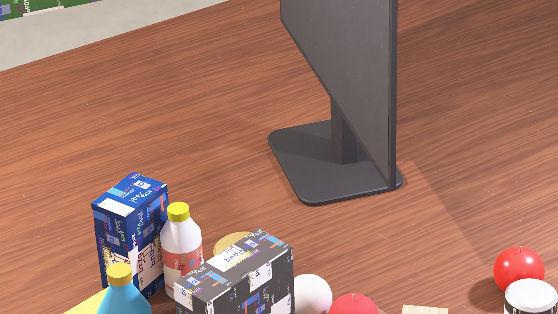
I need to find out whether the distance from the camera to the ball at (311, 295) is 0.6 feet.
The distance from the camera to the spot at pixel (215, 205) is 7.1 feet.
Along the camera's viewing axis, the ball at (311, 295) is 6.1 feet out.
